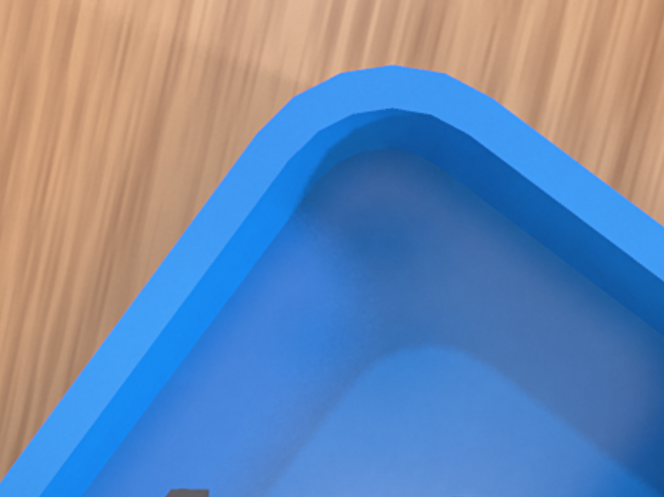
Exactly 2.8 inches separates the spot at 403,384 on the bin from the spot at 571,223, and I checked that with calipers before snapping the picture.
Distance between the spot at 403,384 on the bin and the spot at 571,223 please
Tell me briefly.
2.8 inches, as you mentioned.
